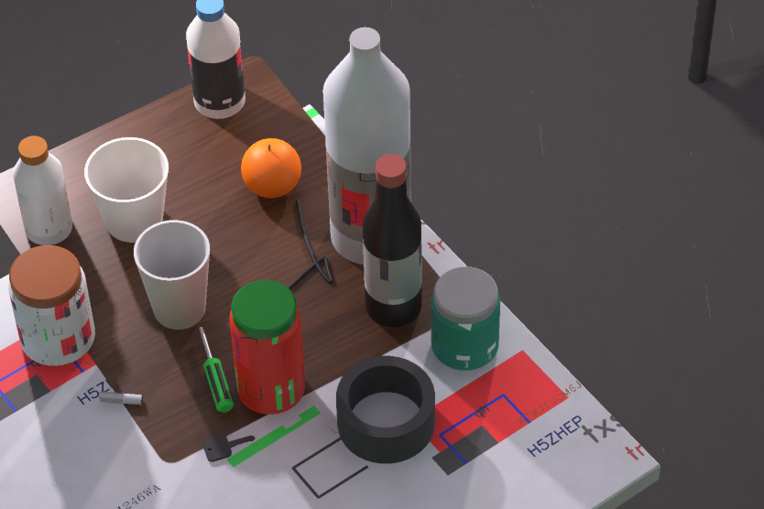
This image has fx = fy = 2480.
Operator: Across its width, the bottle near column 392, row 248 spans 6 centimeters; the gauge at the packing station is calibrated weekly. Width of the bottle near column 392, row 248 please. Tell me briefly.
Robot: Width-wise, the bottle near column 392, row 248 comes in at 6 centimeters.
